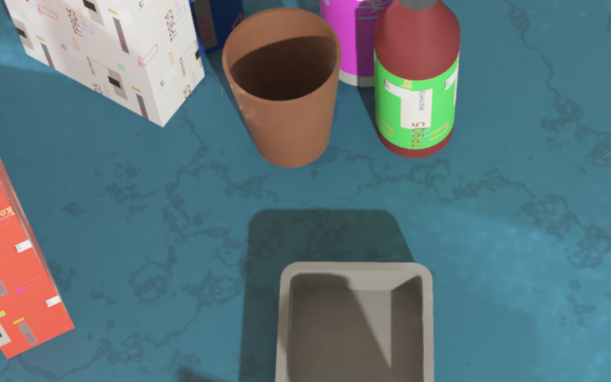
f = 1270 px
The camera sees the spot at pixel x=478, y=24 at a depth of 1.109 meters.
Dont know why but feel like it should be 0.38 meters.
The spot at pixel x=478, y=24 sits 1.109 meters from the camera.
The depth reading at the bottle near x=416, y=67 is 0.935 meters.
